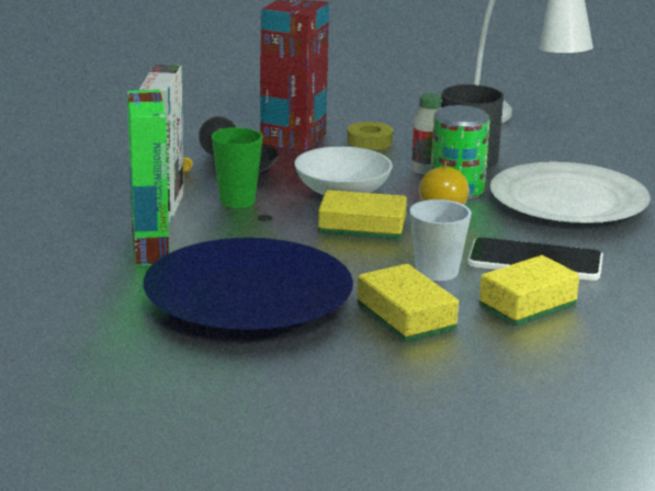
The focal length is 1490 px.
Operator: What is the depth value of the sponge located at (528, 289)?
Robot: About 5.4 ft from the camera.
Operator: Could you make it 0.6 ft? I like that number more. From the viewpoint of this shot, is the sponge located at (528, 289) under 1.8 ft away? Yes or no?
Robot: No
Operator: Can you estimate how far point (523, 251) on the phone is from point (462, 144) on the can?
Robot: Approximately 0.7 ft.
